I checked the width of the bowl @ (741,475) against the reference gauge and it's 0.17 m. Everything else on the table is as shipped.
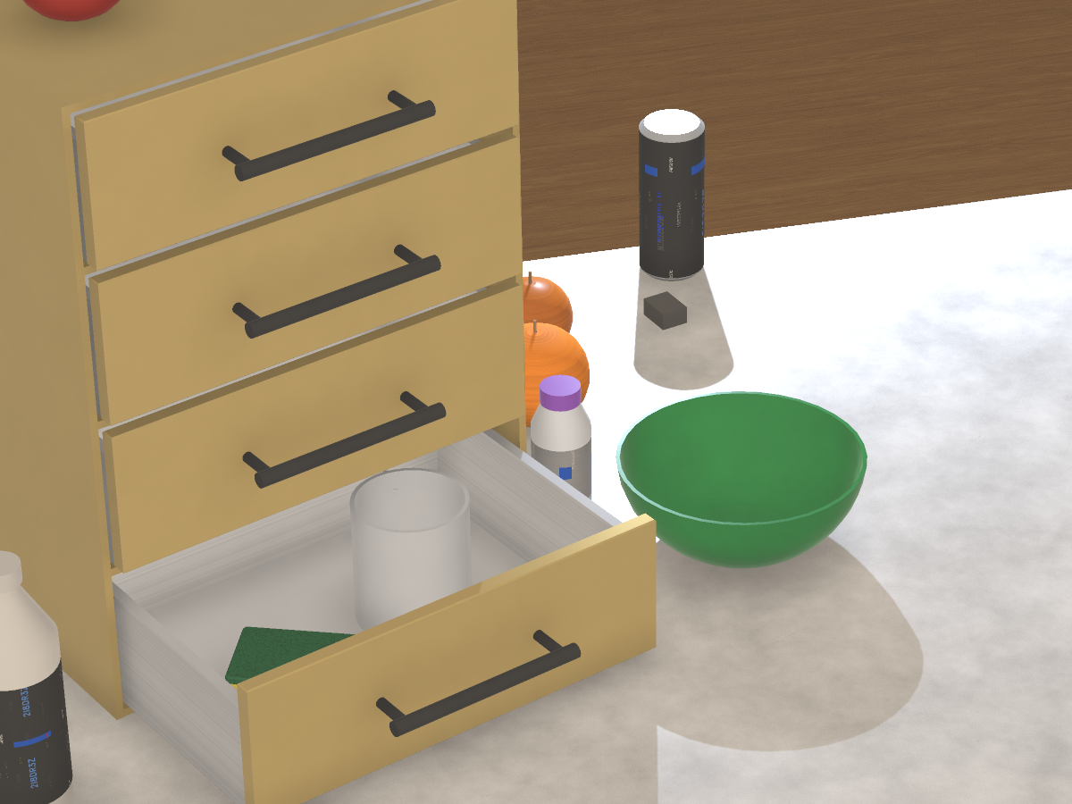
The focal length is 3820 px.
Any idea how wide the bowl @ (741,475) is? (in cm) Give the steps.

Real size = 17.0 cm (from the question)
So the width is 17.0 cm.
